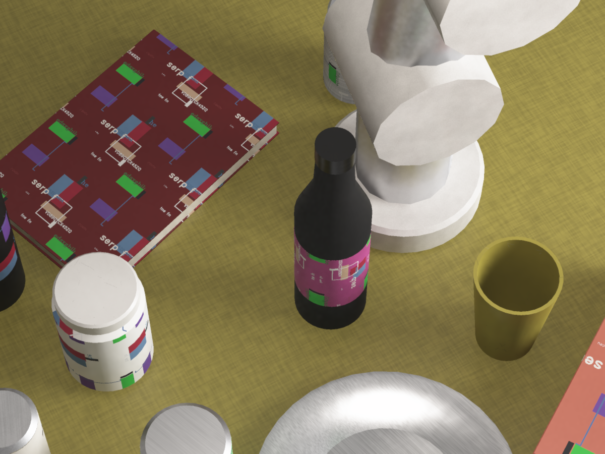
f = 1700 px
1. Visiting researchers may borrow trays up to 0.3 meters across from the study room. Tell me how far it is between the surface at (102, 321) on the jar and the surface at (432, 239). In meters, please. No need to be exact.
roughly 0.3 meters
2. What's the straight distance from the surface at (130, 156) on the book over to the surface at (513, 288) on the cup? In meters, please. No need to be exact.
roughly 0.4 meters
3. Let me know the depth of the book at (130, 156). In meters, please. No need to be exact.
Around 1.5 meters.
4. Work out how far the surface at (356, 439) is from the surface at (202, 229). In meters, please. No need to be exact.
About 0.2 meters apart.
